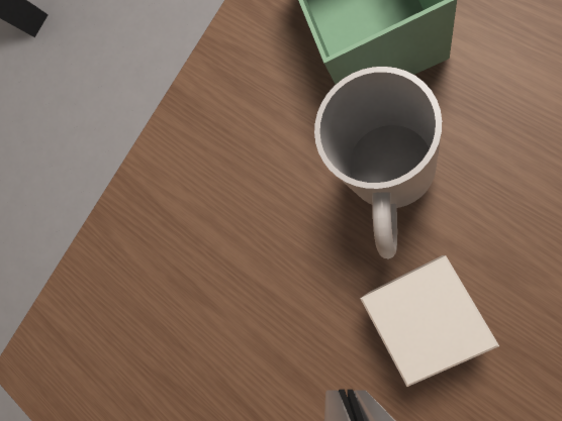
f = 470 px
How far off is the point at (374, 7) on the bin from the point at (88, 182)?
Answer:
About 140.5 cm apart.
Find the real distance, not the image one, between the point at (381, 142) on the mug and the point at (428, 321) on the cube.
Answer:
They're about 13.7 cm apart.
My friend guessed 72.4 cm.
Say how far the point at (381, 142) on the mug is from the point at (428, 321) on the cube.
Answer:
That's roughly 13.7 cm.
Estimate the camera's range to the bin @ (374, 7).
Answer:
The camera is 36.6 cm from the bin @ (374, 7).
